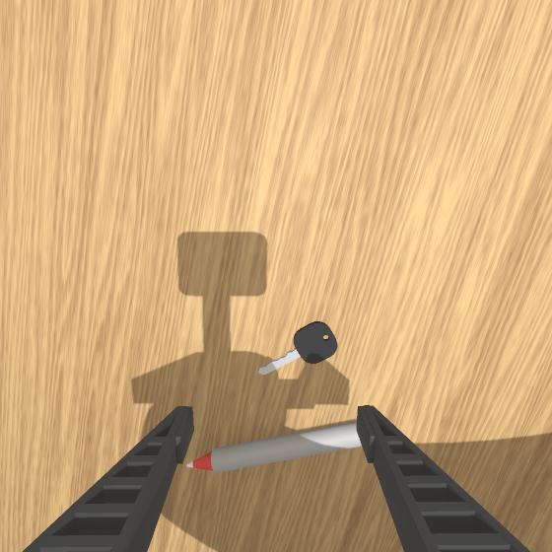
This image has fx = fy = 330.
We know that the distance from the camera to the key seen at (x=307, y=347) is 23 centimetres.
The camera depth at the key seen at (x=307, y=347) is 23 centimetres.
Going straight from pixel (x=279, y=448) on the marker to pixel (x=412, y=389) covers 10.6 centimetres.
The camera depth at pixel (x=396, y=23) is 18.7 centimetres.
